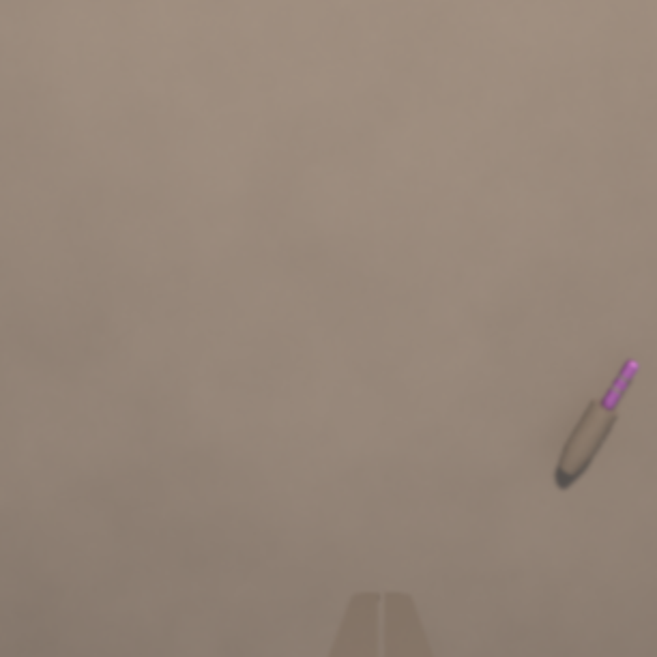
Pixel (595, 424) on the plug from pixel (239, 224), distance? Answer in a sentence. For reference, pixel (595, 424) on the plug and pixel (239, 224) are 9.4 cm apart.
It comes to 9.4 cm.
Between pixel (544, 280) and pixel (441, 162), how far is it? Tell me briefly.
3.6 cm
